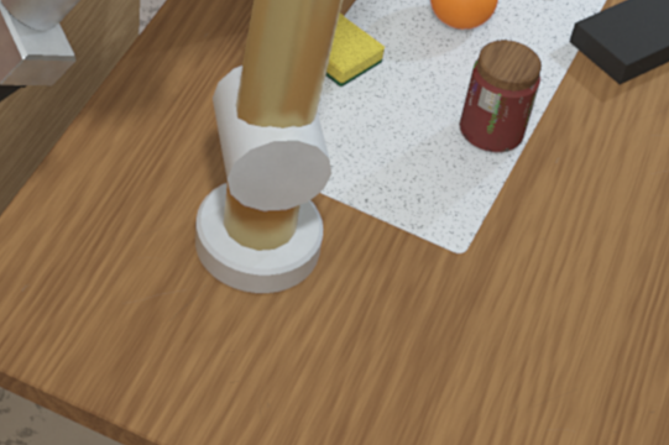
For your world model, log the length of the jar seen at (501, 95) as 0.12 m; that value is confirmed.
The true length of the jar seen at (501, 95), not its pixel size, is 0.12 m.
